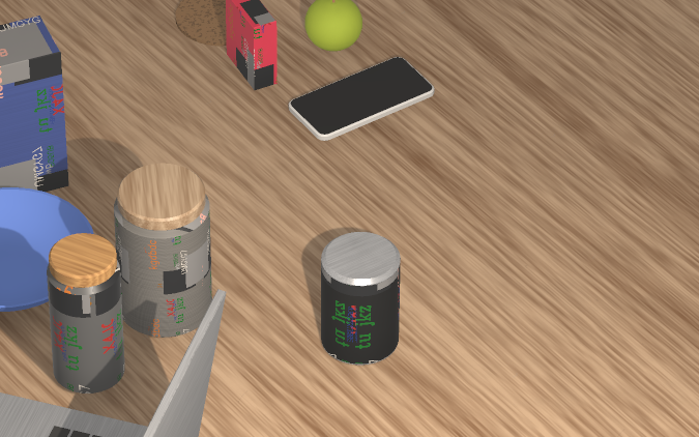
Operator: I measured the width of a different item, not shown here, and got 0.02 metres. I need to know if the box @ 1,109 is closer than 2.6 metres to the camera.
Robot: Nope.
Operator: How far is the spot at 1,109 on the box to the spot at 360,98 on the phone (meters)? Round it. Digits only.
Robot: 0.4
